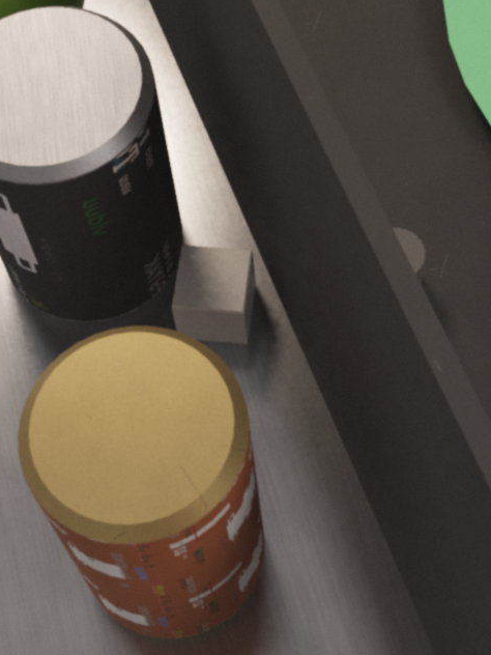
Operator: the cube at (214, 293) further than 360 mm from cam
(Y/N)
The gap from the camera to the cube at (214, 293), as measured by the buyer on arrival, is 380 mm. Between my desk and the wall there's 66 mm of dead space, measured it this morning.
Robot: Y
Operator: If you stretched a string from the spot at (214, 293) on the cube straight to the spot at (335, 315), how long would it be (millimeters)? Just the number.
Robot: 67
